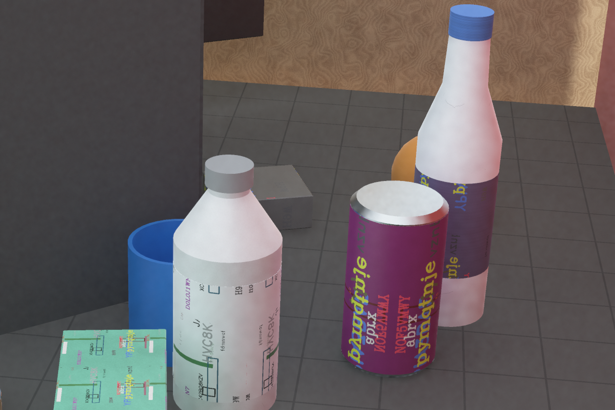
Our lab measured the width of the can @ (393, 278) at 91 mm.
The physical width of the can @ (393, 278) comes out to 91 mm.
